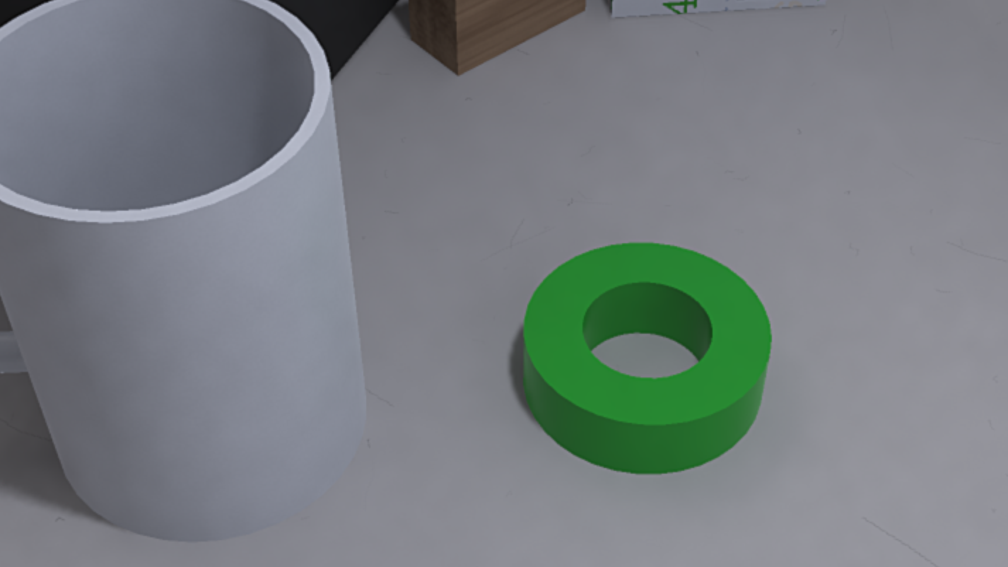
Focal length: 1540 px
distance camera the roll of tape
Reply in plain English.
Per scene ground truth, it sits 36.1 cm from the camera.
The camera is 36.1 cm from the roll of tape.
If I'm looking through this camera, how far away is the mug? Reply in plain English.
The depth is 29.9 cm.
